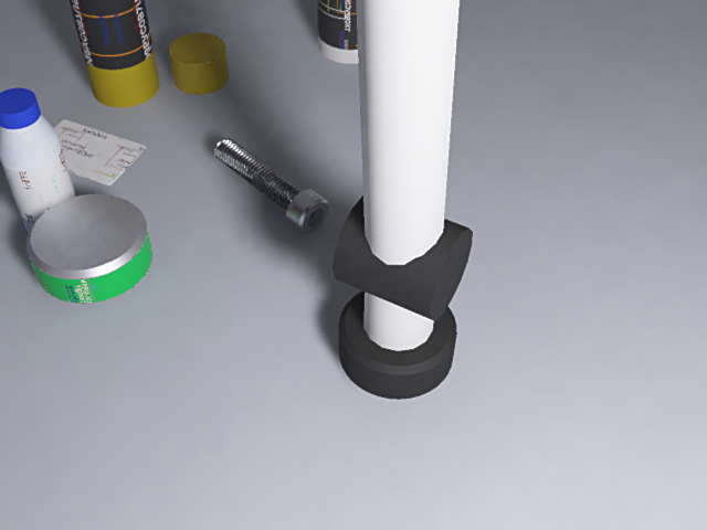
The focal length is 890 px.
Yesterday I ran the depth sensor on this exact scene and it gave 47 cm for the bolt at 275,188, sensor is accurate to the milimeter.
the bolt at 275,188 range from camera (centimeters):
47
